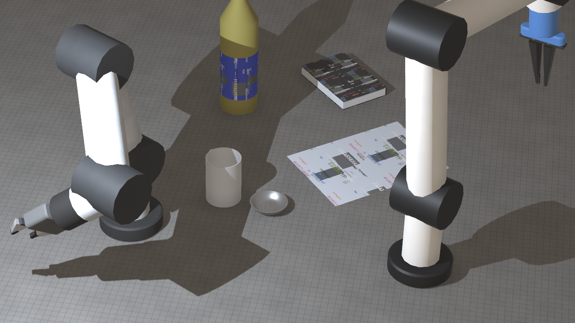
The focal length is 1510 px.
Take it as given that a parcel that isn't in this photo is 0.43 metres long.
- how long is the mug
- 0.13 metres.
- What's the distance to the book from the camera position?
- 3.61 metres.
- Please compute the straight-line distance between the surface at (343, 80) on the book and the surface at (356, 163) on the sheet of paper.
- 0.31 metres.
